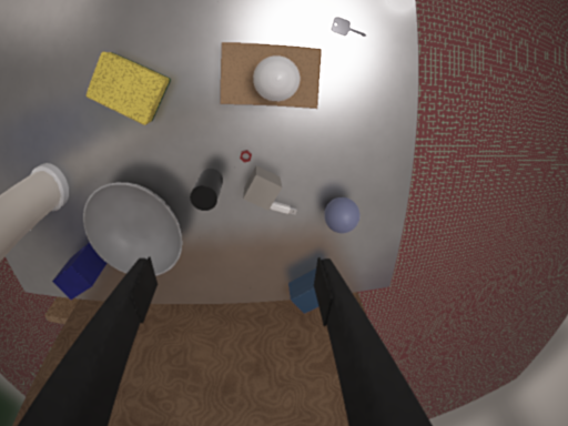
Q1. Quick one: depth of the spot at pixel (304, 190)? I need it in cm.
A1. 43.9 cm

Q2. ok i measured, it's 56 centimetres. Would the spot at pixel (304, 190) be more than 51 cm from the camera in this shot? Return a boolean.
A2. true

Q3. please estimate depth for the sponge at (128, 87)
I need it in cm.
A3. 39.3 cm

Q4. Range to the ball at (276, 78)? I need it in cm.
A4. 36.3 cm

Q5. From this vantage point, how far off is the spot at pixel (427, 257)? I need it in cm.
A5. 183.6 cm

